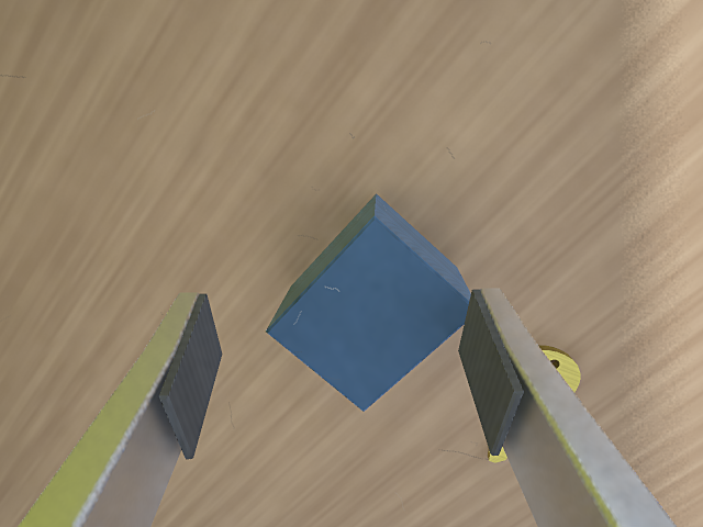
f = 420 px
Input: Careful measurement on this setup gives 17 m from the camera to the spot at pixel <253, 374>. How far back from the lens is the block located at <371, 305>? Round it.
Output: It's about 12 cm away.
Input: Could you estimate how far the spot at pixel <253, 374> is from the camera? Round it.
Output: Roughly 17 cm. The 17 m figure must have the wrong number or unit.
